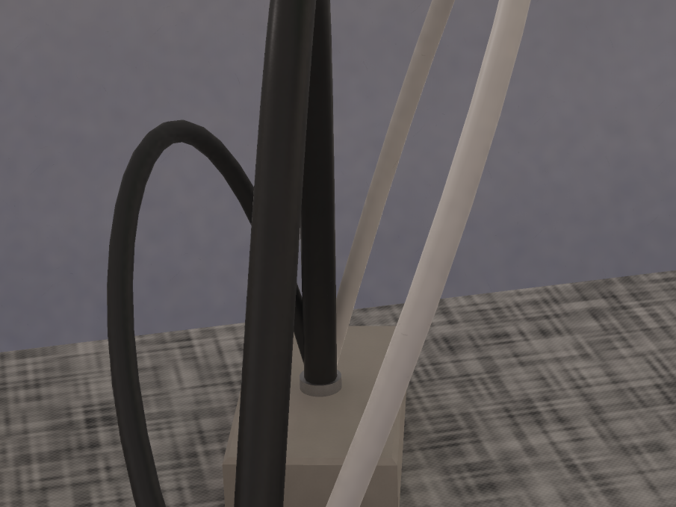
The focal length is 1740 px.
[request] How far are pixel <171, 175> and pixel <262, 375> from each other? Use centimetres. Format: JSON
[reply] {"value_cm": 63.9}
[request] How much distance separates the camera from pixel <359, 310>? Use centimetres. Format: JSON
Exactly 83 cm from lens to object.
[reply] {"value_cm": 83}
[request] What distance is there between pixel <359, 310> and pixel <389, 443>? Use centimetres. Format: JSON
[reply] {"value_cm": 18}
